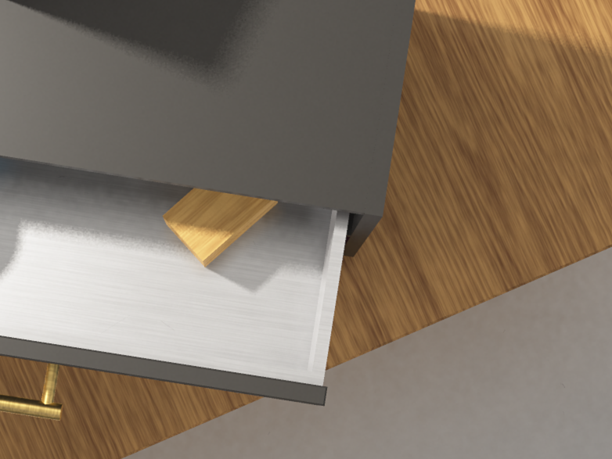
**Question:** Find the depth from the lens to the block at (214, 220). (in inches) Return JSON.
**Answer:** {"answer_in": 46.8}

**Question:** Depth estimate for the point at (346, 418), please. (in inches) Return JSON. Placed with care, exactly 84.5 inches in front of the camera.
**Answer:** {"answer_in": 84.5}

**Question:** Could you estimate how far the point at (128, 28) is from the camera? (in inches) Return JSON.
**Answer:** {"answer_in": 46.1}

